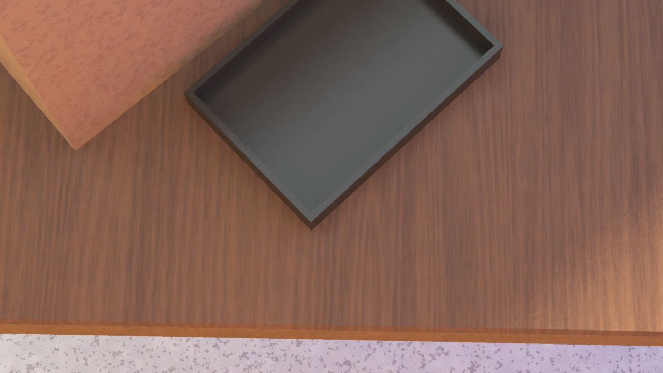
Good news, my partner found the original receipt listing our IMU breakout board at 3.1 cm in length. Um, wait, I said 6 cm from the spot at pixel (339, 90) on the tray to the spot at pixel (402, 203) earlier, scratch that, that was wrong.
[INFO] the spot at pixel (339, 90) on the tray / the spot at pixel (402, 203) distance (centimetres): 6.1
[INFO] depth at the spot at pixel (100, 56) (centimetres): 52.1
